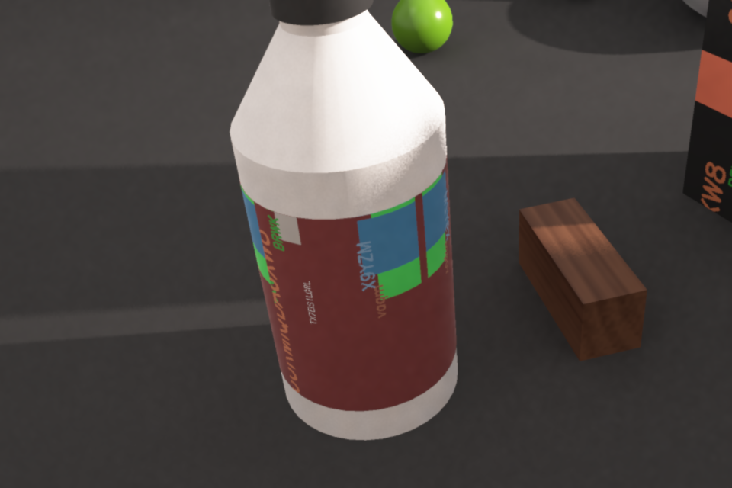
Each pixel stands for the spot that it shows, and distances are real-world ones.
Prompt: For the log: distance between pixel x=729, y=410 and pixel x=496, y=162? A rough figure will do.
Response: 19 cm

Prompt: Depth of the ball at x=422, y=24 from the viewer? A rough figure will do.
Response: 55 cm

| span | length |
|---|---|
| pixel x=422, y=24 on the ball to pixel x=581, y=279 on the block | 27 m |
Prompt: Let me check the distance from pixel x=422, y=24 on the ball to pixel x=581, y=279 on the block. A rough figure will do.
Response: It looks closer to 27 cm, so I'd double-check that 27 m.

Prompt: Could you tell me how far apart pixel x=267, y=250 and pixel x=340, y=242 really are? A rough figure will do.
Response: 3 cm

